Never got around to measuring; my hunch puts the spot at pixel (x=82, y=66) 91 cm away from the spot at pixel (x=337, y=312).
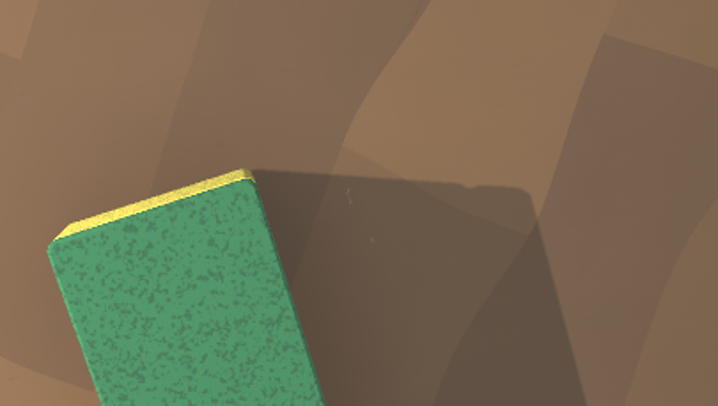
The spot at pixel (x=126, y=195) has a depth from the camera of 30.5 cm.
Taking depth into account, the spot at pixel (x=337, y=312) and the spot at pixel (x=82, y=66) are 11.6 cm apart.
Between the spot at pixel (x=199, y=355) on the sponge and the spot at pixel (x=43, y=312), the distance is 6.4 cm.
